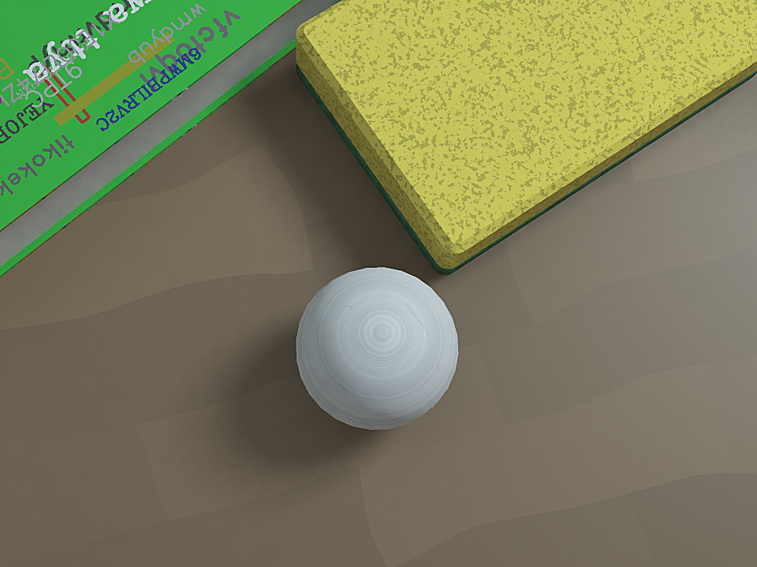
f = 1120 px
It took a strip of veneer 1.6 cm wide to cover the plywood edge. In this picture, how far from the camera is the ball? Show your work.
Physical size: about 3.8 cm
Opposite edges: (296, 348), (457, 348)
Size in pixels = 457 - 296 = 161 px
Depth = focal length * physical size / size in pixels = 1120 * 3.8 / 161 = 26.4 cm
